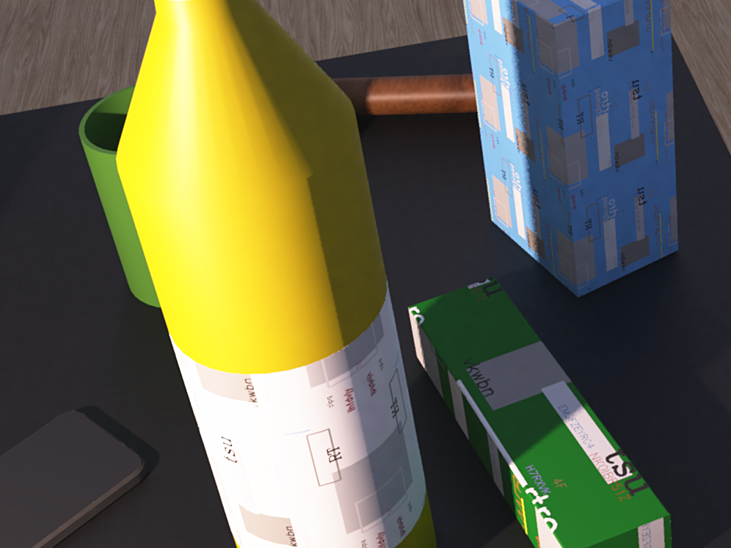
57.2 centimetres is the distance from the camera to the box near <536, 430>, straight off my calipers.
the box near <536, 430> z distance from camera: 57.2 centimetres
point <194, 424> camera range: 65.2 centimetres
